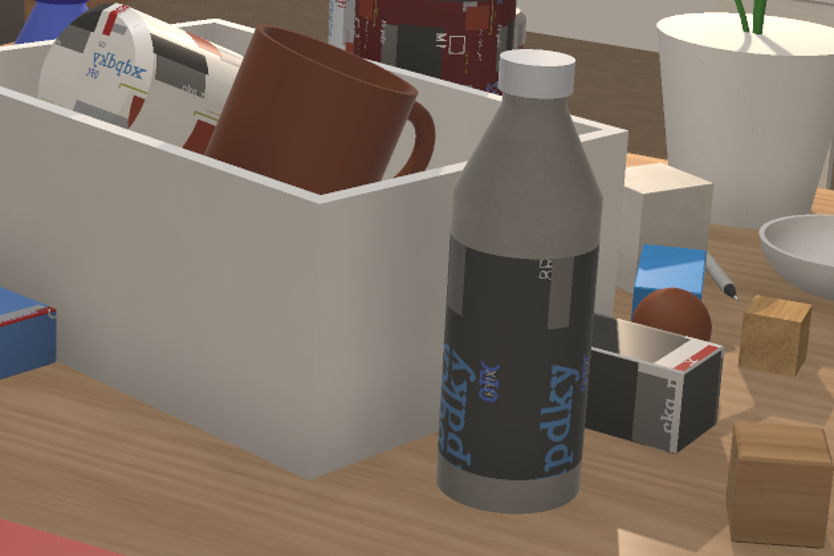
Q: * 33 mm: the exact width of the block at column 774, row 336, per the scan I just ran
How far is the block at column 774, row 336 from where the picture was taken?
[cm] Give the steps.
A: Physical size ≈ 3.3 cm (as stated)
Opposite edges: (742, 330), (807, 341)
Apparent size = √((807 − 742)² + (341 − 330)²) = 66 px
Focal length ≈ 1910 px
Distance from the camera = focal length × physical size / apparent size = 1910 × 3.3 / 66 = 95.5 cm
